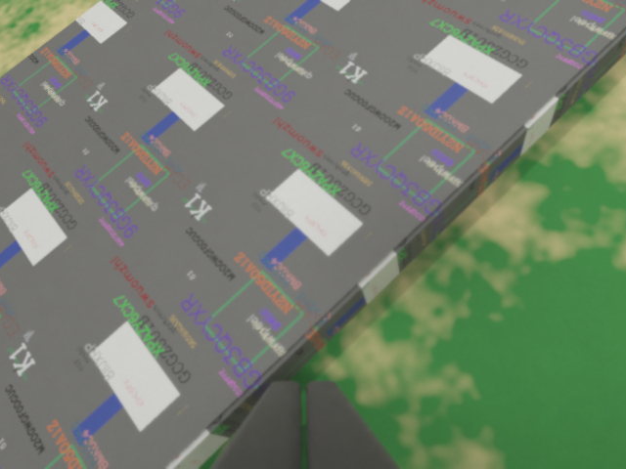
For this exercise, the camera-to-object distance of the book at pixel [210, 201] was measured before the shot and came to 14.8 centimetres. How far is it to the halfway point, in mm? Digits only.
74

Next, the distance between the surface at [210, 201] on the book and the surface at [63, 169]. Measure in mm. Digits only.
56

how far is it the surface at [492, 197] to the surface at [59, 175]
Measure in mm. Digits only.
135

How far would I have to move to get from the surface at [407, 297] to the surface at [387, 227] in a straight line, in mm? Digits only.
21

